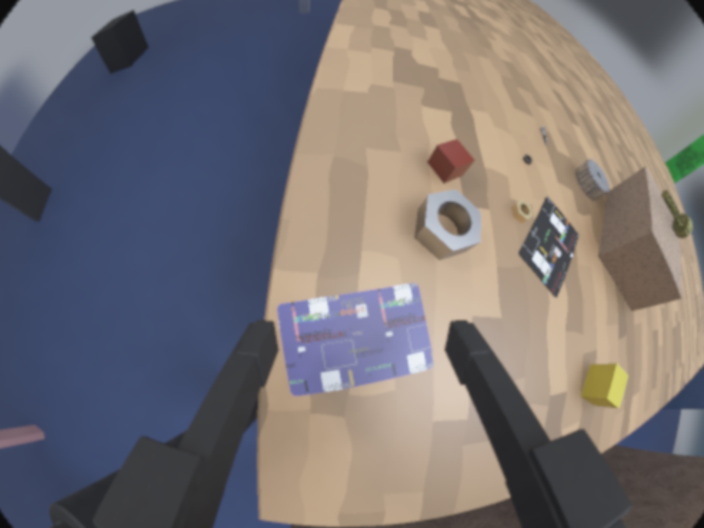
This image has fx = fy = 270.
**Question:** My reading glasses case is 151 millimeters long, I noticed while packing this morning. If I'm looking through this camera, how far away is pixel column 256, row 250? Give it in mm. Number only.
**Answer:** 1087

